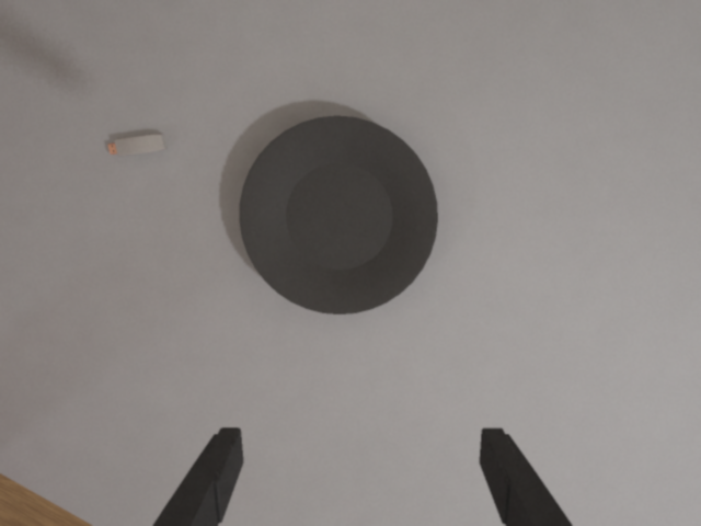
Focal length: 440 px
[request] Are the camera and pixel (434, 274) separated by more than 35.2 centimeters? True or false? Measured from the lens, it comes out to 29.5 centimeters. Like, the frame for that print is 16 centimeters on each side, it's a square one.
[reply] False.
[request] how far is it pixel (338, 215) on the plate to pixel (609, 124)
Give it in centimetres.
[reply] 17.5 centimeters.
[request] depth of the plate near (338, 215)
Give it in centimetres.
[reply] 28.5 centimeters.
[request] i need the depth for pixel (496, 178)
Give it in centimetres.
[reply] 28 centimeters.
